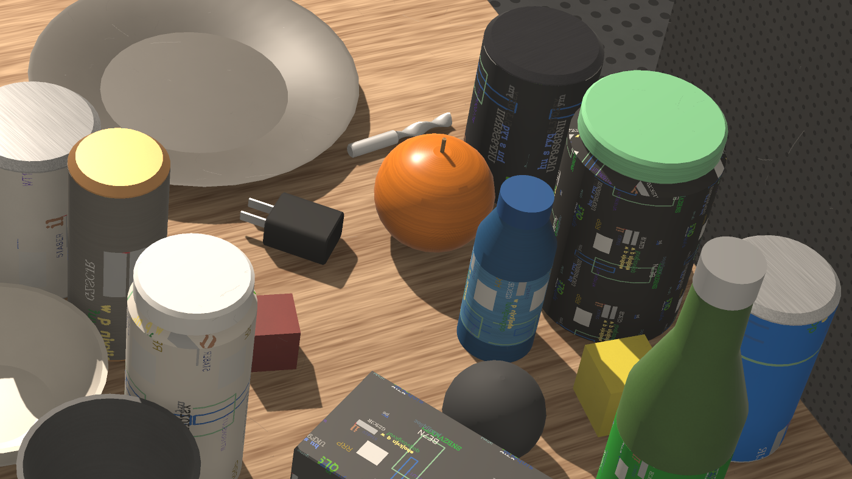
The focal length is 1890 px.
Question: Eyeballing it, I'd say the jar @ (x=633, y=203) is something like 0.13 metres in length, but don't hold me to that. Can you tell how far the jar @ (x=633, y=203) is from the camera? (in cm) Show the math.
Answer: True size ≈ 16.2 cm
Edge pixels: (598, 342), (665, 73)
Size in pixels = √((665 − 598)² + (342 − 73)²) = 277 px
Distance from the camera = focal length × true size / size in pixels = 1890 × 16.2 / 277 = 110.5 cm
